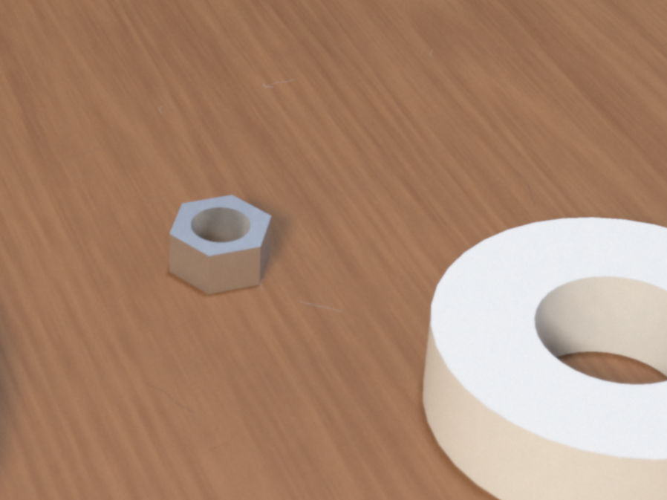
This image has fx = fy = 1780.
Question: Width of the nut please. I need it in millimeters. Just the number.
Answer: 21

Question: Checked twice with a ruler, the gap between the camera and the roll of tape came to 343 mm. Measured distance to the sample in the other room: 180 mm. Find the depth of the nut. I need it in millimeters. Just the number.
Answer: 400

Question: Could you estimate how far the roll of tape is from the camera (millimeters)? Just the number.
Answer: 343

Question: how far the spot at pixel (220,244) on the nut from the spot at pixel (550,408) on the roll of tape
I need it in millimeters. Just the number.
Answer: 92

